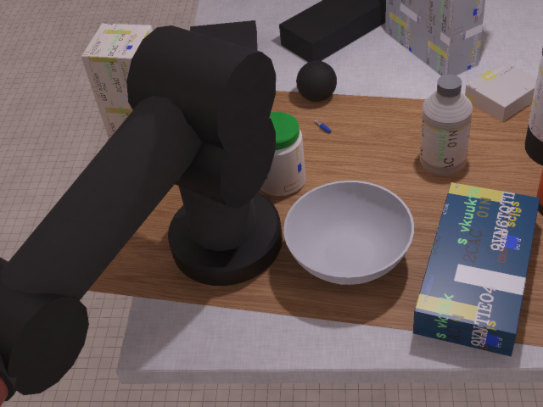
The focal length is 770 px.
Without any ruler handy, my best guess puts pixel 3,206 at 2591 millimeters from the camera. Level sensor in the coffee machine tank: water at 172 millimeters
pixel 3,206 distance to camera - 2158 millimeters
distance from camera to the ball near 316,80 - 1124 millimeters
